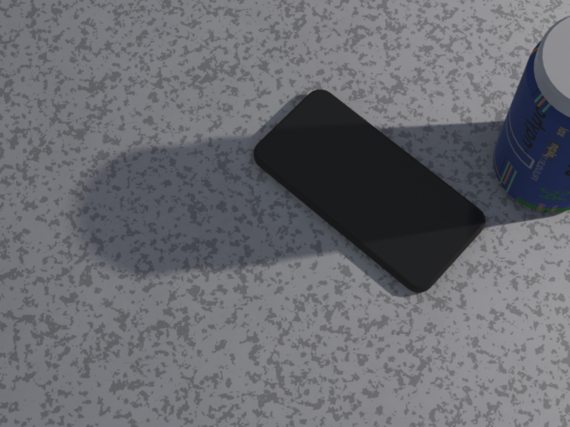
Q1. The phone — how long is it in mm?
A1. roughly 147 millimeters

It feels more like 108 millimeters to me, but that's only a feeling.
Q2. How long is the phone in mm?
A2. roughly 147 millimeters

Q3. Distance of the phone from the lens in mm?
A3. roughly 706 millimeters

